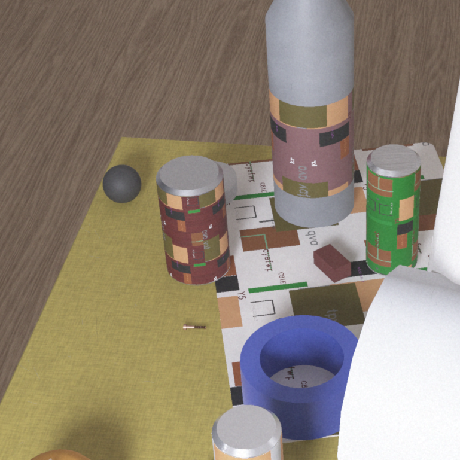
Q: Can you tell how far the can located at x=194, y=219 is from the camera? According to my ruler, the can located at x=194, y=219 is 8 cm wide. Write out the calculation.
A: Real size ≈ 8.0 cm, as given
Edges: (162, 223), (226, 217)
Apparent size = √((226 - 162)² + (223 - 217)²) = 64 px
Focal length ≈ 1230 px
Depth = focal length × real size / apparent size = 1230 × 8.0 / 64 = 153.8 cm
